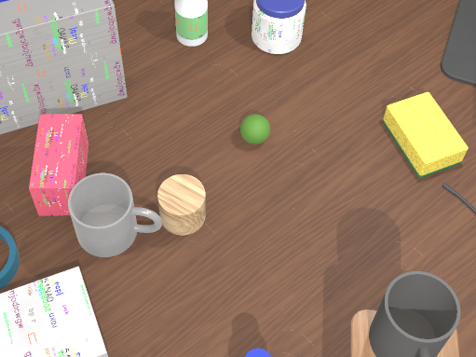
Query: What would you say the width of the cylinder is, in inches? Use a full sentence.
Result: The width of the cylinder is 2.3 inches.
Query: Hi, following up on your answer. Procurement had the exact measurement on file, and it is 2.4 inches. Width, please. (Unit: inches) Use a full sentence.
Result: Edge to edge, the cylinder spans 2.4 inches.
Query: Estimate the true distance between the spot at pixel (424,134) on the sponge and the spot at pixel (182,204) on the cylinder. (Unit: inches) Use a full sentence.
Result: The direct distance between the spot at pixel (424,134) on the sponge and the spot at pixel (182,204) on the cylinder works out to 14.3 inches.
